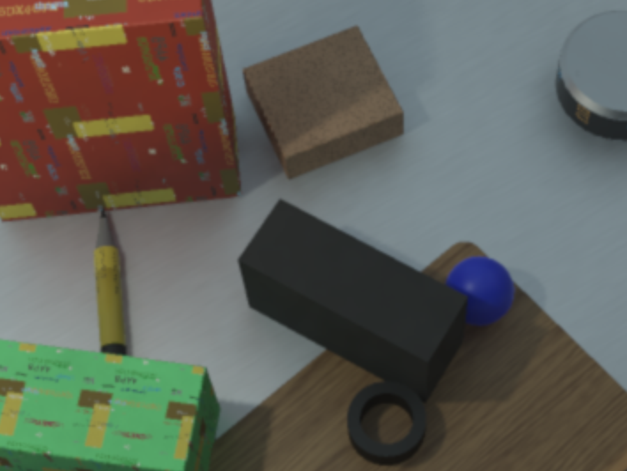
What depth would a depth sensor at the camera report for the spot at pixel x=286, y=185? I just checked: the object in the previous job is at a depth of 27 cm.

Depth: 93.4 cm.

